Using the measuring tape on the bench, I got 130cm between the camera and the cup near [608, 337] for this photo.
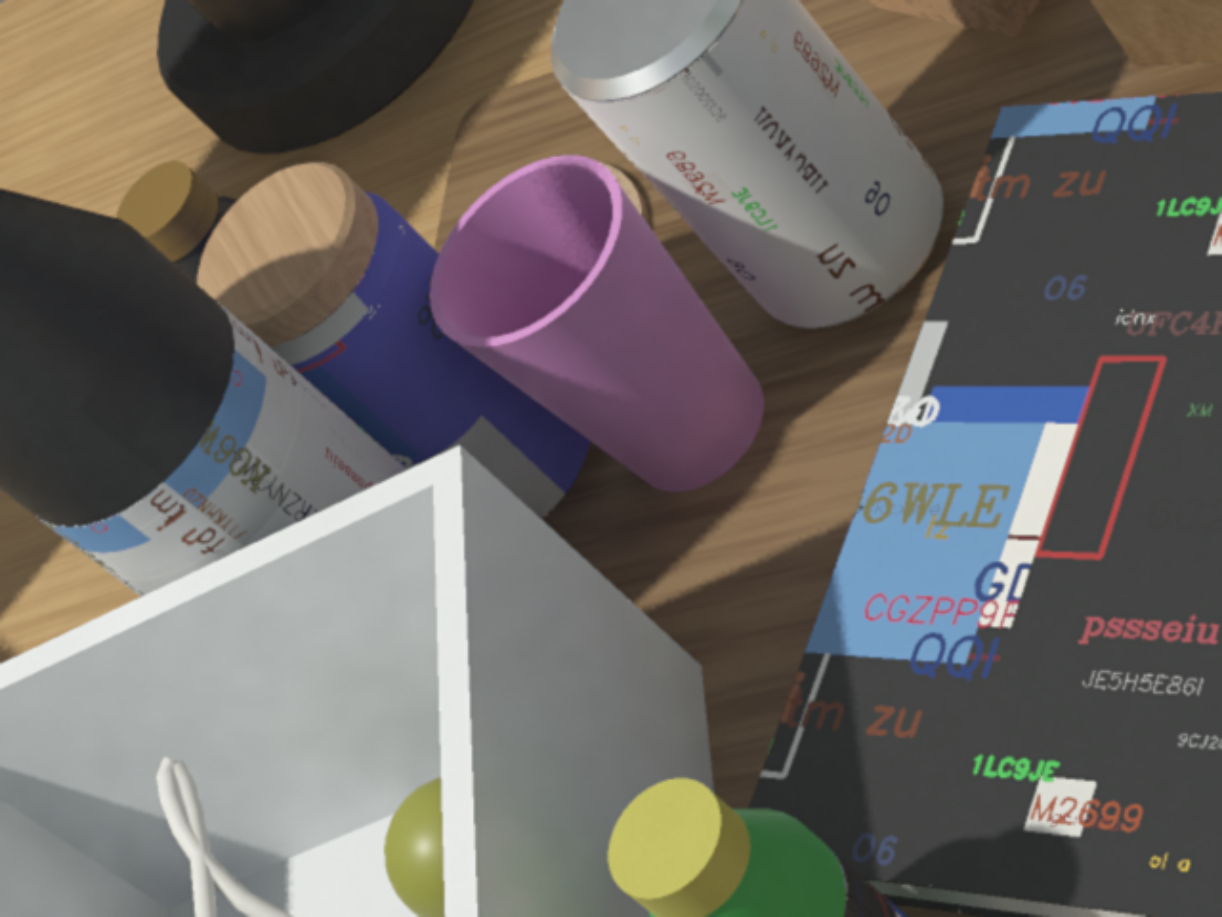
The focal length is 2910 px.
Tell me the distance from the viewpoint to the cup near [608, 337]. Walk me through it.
Distance from the camera = 130.0 cm (your figure)
So the depth is 130.0 cm.
